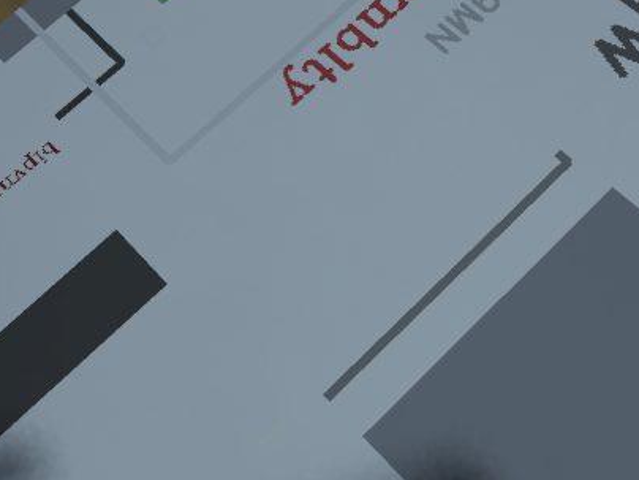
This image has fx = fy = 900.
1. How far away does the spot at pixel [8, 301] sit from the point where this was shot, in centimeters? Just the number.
17.7
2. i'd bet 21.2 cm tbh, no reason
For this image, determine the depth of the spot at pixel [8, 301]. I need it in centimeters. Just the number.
17.7
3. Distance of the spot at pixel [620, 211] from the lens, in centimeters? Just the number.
16.7
